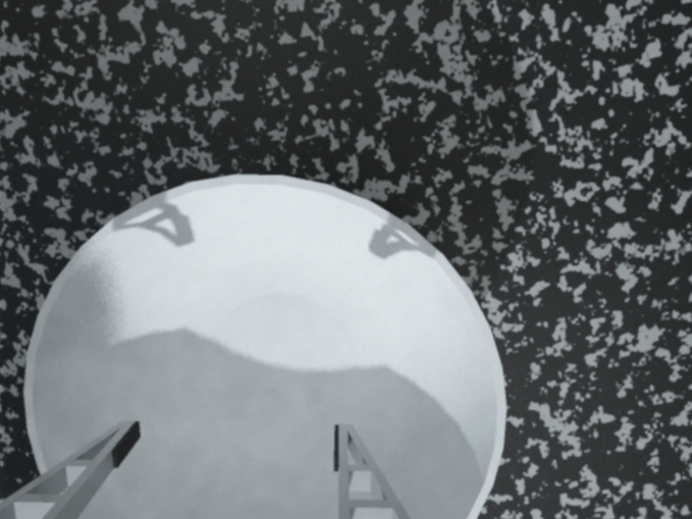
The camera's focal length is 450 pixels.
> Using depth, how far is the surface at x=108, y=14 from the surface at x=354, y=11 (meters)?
0.102
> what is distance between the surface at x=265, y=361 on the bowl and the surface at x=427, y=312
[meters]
0.077
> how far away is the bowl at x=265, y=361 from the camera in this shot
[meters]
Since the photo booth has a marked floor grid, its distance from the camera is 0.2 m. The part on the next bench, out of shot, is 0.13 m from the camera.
0.2
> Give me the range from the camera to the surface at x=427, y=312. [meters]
0.177
